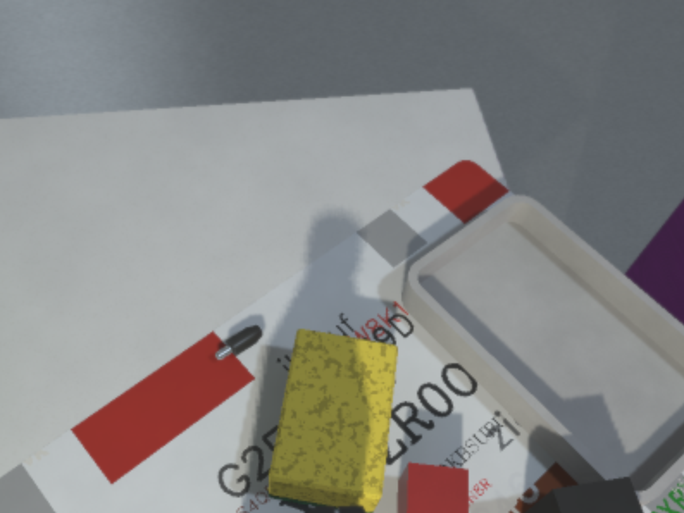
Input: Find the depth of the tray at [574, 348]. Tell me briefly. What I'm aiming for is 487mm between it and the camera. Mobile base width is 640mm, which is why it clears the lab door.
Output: About 499mm.
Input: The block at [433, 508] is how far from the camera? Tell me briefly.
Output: Estimated at 397mm.
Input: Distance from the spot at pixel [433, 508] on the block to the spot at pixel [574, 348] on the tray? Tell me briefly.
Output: Around 163mm.
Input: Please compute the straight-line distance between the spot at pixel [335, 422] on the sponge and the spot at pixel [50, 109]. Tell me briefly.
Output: Around 1474mm, point to point.
